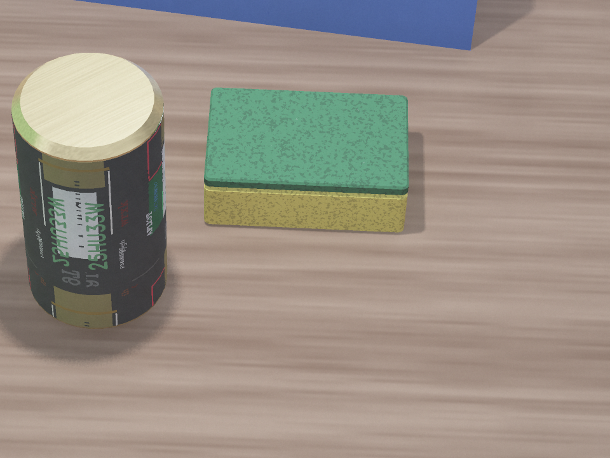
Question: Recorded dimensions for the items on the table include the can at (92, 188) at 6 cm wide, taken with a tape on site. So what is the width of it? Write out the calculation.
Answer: Real size = 6.0 cm (your figure)
Answer: 6.0 cm
